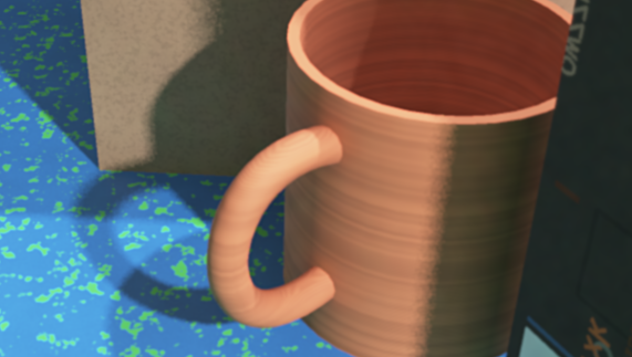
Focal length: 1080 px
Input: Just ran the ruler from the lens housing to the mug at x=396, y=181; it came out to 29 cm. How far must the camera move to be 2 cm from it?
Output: 27 cm
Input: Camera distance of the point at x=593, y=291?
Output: approx. 25.7 cm
